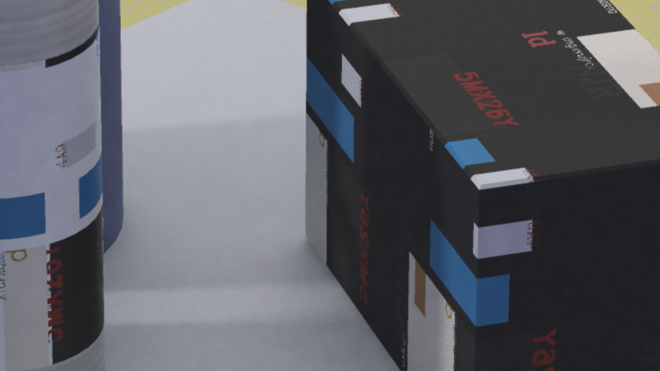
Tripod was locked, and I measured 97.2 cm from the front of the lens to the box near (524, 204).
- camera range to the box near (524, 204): 97.2 cm
